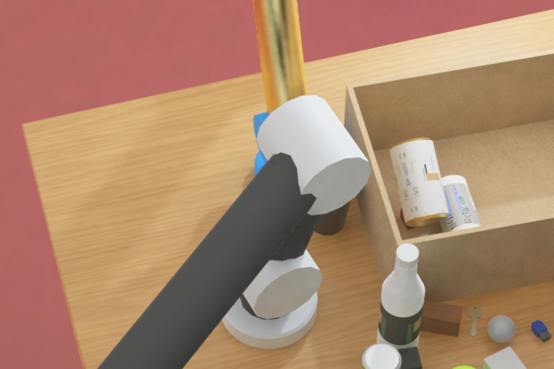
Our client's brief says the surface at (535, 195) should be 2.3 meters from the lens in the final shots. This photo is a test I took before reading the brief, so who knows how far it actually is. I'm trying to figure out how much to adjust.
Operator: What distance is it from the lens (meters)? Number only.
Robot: 2.7
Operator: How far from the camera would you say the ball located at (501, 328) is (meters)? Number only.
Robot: 2.5
